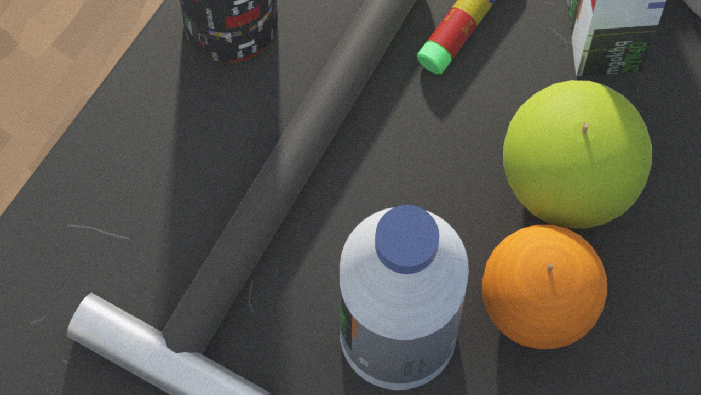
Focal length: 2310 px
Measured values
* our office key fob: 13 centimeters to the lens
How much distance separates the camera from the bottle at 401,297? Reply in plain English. The bottle at 401,297 has a depth from the camera of 110.2 centimeters.
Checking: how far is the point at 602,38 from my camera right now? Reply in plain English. The camera is separated from the point at 602,38 by 124 centimeters.
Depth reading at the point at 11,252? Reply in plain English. The point at 11,252 is at a depth of 125.8 centimeters.
